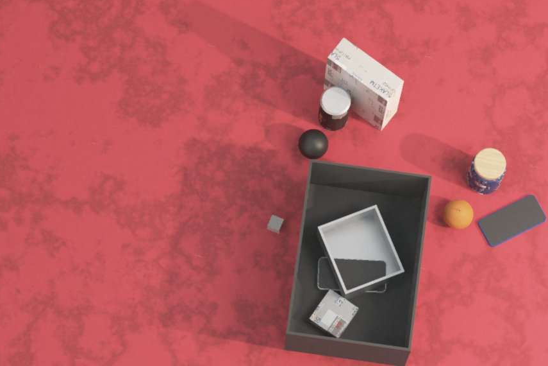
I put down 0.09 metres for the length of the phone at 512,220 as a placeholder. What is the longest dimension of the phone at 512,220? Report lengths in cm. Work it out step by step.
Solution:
Distance ~ 463.4 cm
Endpoints: (484, 234), (540, 206)
Span in the image = sqrt((540 - 484)**2 + (234 - 206)**2) = 63 px
Focal length ~ 2130 px
Real span = distance * span in the image / focal length = 463.4 * 63 / 2130 = 13.7 cm
